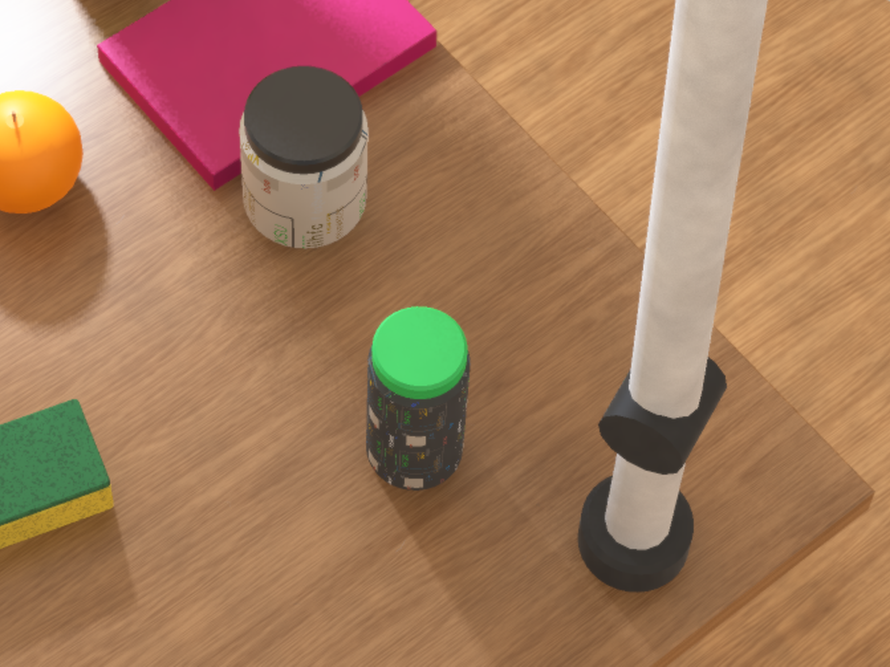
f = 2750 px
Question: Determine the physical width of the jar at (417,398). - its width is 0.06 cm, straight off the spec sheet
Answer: Roughly 0.06 m. The 0.06 cm figure must have the wrong number or unit.

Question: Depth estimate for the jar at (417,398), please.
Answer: 1.64 m.

